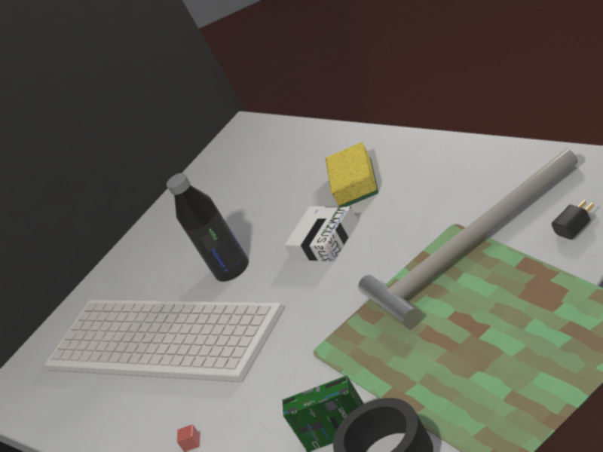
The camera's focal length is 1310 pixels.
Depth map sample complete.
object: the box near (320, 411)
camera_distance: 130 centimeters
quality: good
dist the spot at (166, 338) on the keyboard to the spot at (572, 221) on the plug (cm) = 50
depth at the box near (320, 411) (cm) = 130
